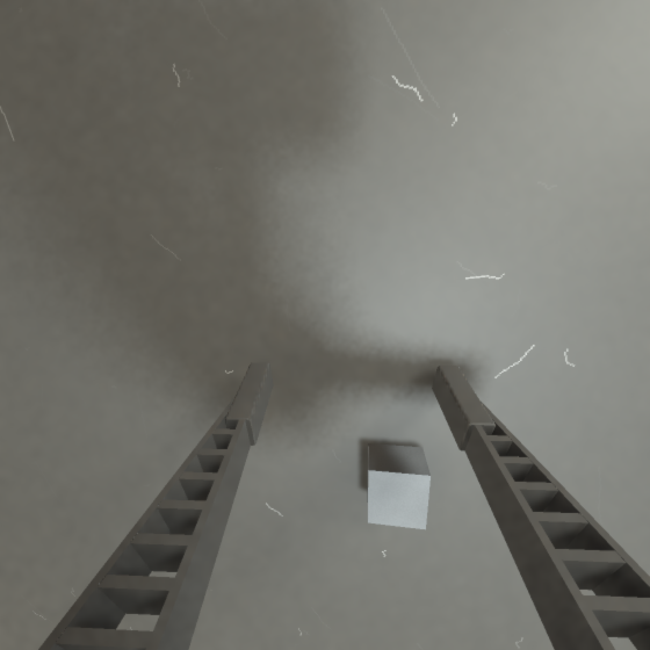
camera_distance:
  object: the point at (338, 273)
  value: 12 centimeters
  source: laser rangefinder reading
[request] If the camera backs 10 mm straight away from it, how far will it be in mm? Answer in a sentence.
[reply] Going by the figure you gave, it's 130 mm.
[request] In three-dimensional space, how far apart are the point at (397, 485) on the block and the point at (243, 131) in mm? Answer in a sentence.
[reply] In the real scene, the point at (397, 485) on the block and the point at (243, 131) are separated by 168 mm, point to point.
